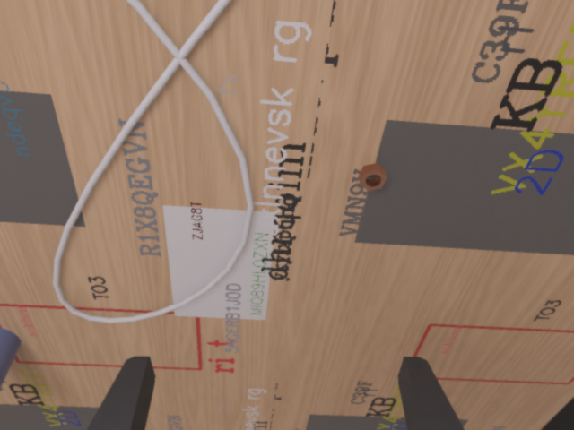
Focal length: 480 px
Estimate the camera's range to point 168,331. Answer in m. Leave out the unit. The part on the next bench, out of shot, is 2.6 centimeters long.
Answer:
0.363
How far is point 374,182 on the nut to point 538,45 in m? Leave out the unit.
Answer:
0.1
